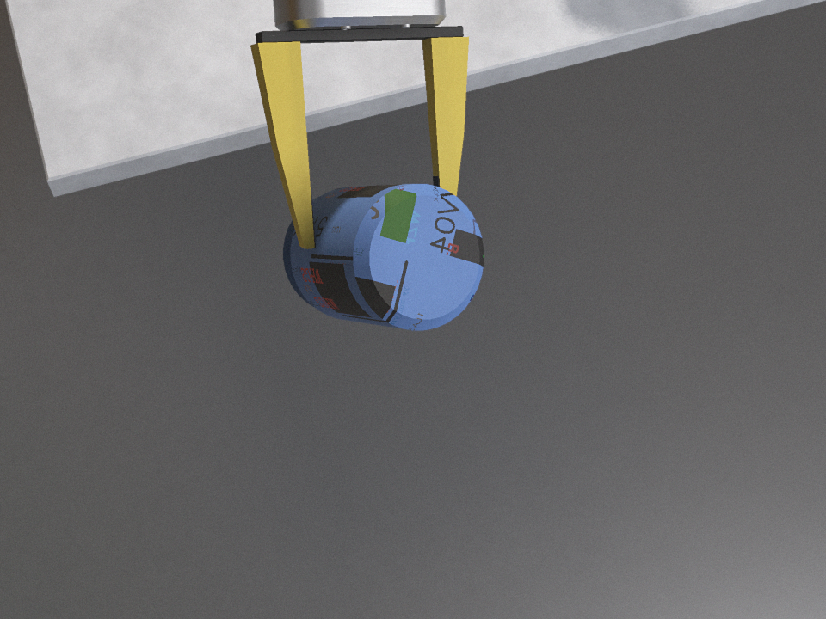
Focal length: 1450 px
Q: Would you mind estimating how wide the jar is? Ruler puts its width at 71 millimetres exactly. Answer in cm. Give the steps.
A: Real span ≈ 7.1 cm (your figure)
So the width is 7.1 cm.
